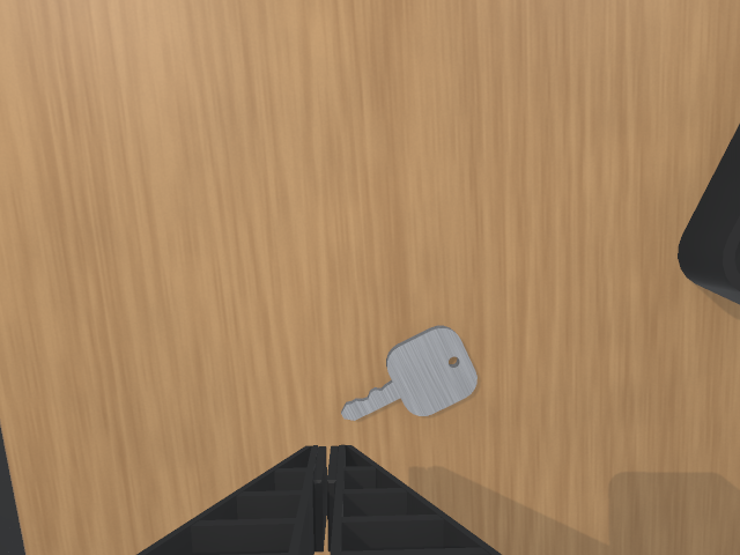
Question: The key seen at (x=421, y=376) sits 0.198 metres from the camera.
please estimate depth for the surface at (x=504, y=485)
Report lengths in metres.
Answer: roughly 0.213 metres

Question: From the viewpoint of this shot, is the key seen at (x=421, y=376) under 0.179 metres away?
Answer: no

